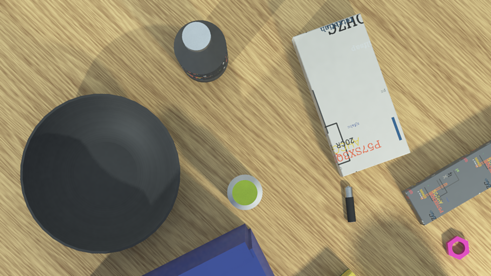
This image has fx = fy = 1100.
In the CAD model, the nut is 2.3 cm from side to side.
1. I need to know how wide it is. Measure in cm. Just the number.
2.3
